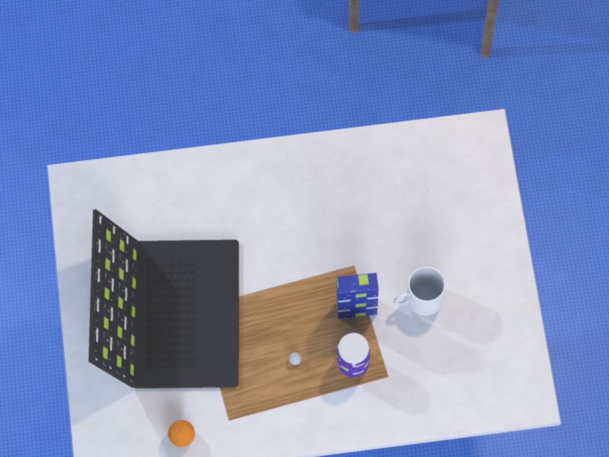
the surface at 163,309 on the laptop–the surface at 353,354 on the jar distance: 0.47m
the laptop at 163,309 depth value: 4.63m
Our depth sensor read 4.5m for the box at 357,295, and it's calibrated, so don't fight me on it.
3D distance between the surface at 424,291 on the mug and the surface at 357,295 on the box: 0.22m
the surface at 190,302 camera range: 4.65m
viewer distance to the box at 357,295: 4.5m
